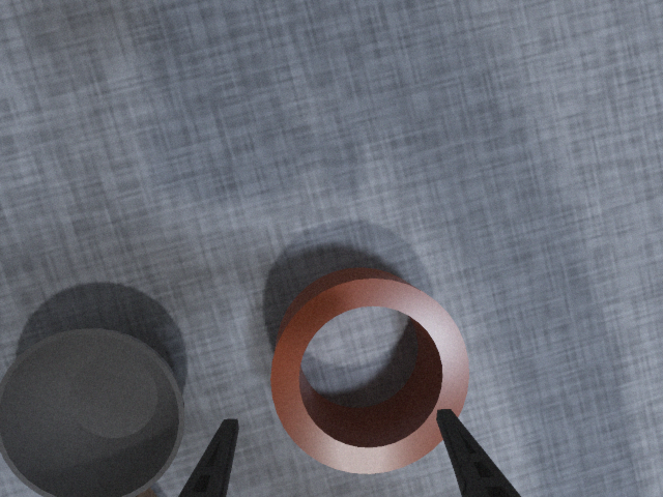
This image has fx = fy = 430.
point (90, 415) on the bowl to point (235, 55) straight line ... 23.3cm
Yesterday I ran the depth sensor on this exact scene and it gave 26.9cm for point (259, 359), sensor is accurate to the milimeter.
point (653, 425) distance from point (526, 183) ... 18.8cm
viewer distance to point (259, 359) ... 26.9cm
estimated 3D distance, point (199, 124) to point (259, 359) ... 14.8cm
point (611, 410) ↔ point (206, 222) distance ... 29.3cm
